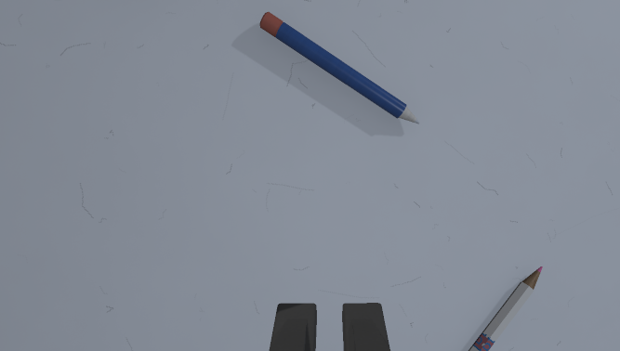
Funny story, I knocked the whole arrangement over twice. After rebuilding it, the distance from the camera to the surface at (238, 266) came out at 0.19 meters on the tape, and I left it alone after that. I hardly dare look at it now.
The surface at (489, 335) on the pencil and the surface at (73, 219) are 0.23 meters apart.
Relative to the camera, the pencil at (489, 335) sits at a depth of 0.19 meters.
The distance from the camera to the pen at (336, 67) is 0.19 meters.
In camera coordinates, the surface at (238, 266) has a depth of 0.19 meters.
